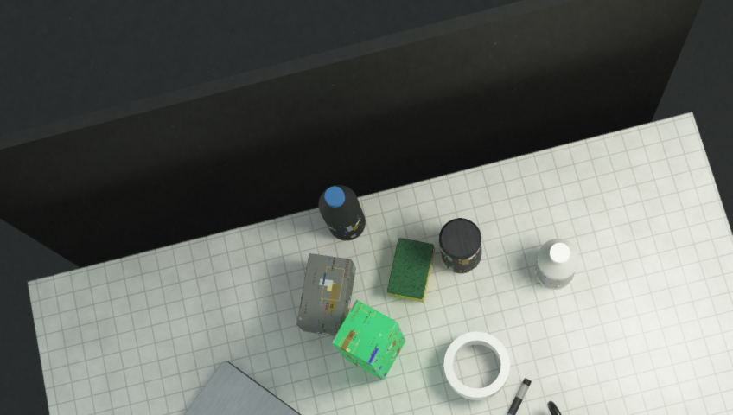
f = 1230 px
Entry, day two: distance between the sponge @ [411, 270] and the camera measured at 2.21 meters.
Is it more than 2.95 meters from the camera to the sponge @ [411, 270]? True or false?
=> False.
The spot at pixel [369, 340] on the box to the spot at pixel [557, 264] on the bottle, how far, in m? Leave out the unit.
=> 0.35
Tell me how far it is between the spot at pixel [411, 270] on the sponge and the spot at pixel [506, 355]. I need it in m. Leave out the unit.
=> 0.23
